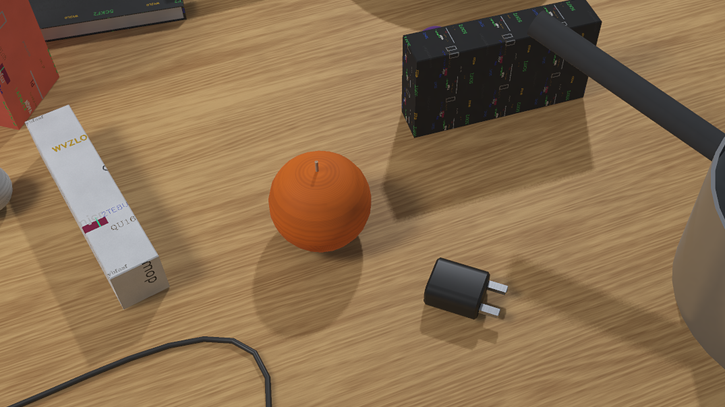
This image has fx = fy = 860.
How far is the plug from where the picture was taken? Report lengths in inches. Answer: approximately 25.3 inches
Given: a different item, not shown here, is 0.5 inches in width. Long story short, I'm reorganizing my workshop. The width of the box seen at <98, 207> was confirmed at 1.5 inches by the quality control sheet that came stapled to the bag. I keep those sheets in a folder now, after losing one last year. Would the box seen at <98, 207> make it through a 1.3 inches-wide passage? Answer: nope
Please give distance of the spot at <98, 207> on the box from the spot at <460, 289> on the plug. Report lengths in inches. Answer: approximately 11.2 inches
